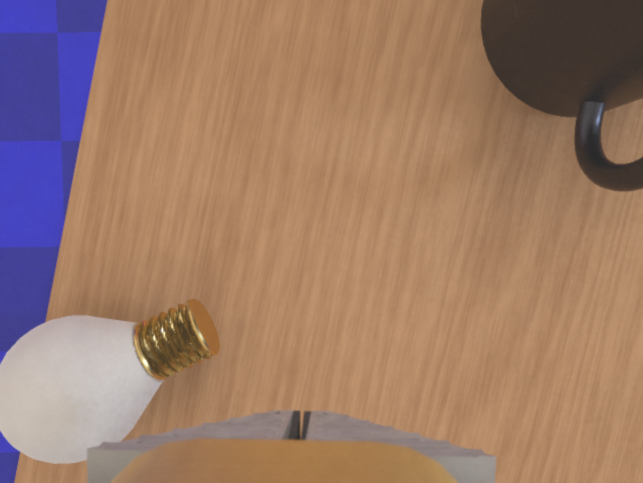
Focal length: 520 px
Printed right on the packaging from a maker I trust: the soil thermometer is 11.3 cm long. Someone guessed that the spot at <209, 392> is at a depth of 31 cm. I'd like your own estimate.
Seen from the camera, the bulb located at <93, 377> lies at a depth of 19.3 cm.
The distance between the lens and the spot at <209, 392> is 24.5 cm.
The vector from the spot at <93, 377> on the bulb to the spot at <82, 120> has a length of 11.8 cm.
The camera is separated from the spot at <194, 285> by 24.2 cm.
